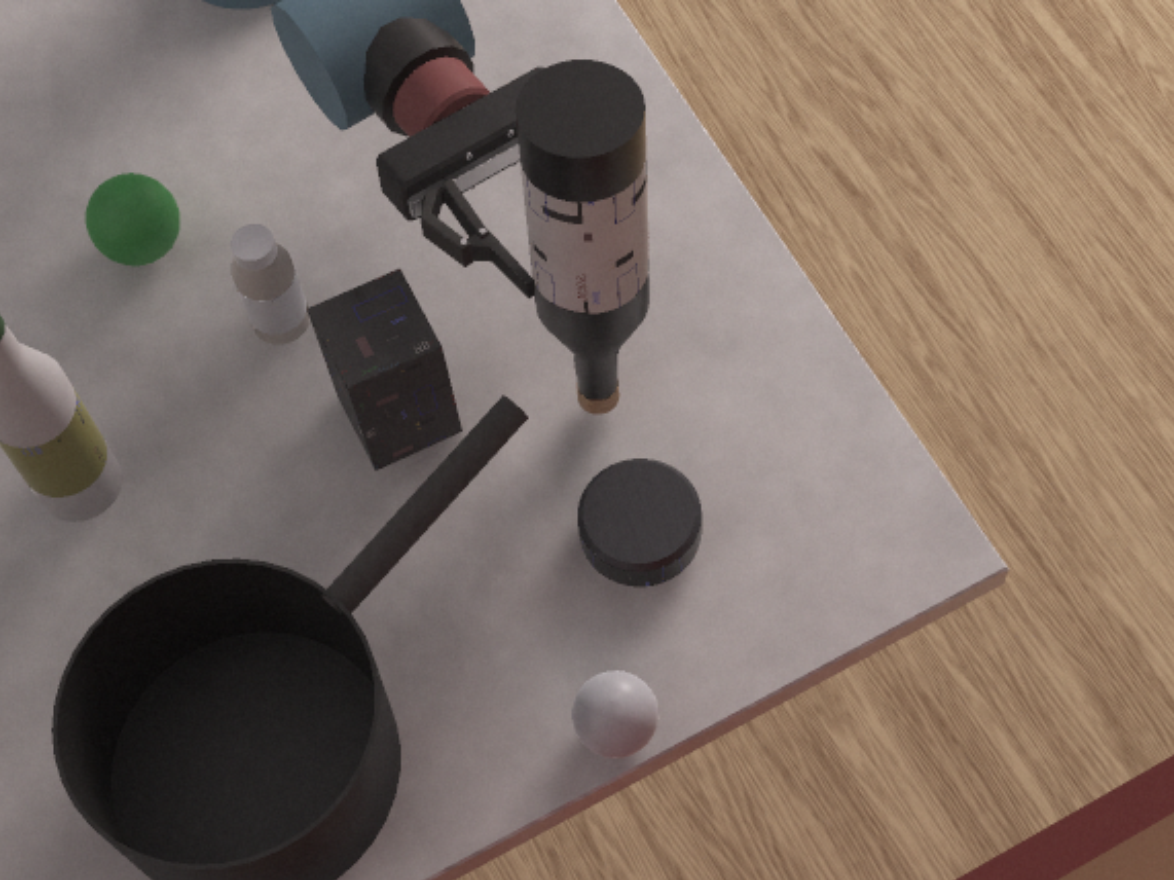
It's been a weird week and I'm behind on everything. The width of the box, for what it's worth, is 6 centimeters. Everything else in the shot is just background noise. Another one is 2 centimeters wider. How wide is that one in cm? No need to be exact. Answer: 8 centimeters
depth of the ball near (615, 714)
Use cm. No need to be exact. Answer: About 103 centimeters
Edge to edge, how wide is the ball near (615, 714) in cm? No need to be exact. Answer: About 4 centimeters
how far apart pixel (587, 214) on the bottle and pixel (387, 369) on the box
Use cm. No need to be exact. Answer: About 16 centimeters
